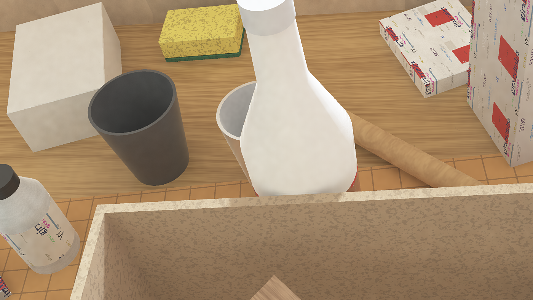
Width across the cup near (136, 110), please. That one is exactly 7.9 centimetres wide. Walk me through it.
True size = 7.9 cm (from the question)
No estimate is needed, so the answer is 7.9 cm.
